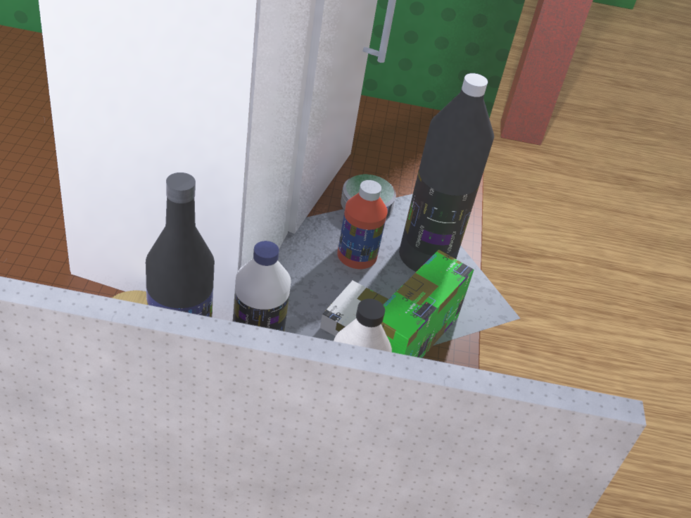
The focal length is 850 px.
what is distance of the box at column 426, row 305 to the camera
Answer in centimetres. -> Close to 108 centimeters.
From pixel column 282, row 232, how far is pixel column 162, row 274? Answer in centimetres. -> It comes to 35 centimeters.
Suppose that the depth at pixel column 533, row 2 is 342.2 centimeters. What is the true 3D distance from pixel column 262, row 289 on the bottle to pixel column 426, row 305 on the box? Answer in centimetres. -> It comes to 21.3 centimeters.
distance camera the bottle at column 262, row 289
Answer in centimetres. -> Depth: 101.7 centimeters.
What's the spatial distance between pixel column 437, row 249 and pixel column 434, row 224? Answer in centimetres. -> It comes to 4.7 centimeters.
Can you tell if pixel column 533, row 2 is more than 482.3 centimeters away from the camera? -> No.
